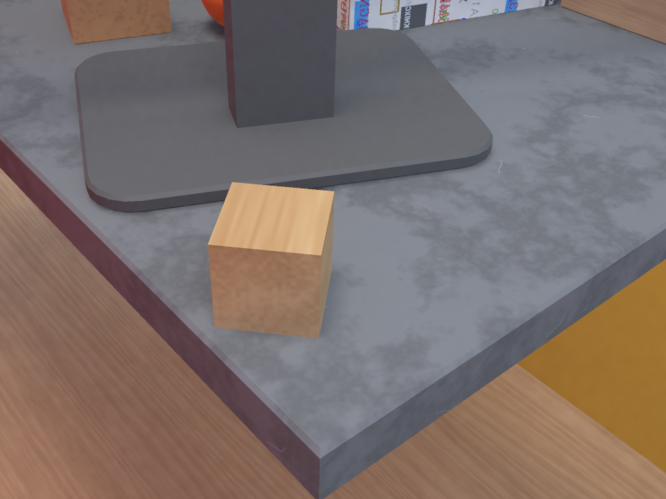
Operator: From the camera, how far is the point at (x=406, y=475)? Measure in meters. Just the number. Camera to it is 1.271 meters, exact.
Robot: 1.271
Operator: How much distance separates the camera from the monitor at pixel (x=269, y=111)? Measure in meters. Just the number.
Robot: 0.449
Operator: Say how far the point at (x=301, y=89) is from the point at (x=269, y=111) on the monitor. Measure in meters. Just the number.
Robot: 0.021
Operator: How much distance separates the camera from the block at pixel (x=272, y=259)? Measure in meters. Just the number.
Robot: 0.314
